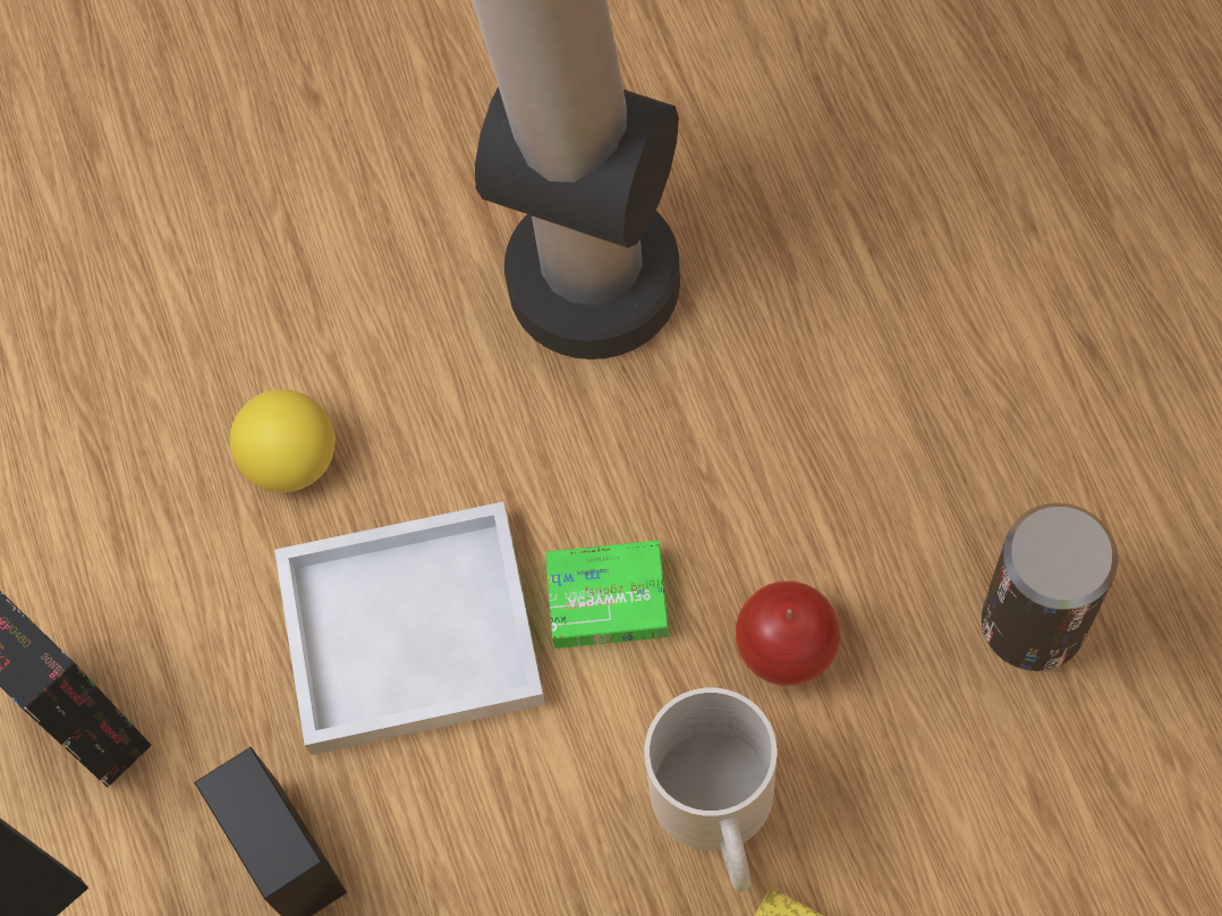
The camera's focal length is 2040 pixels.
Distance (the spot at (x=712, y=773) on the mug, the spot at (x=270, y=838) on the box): 27 centimeters
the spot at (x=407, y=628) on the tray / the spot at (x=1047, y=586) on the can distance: 40 centimeters
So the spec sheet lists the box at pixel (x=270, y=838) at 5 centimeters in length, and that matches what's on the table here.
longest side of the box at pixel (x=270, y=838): 5 centimeters
